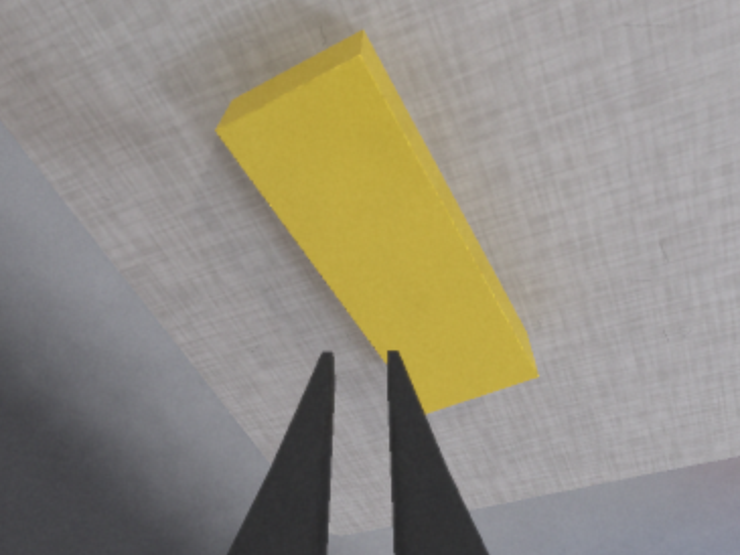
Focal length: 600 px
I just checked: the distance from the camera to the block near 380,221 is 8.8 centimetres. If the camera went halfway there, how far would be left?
4.4 centimetres

